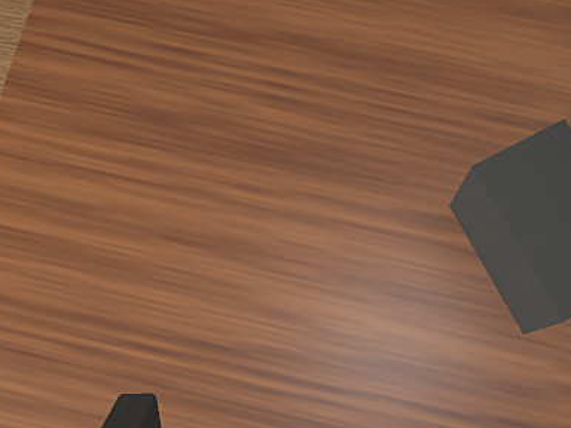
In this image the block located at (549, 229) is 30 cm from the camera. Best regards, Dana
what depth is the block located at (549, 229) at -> 30 cm.
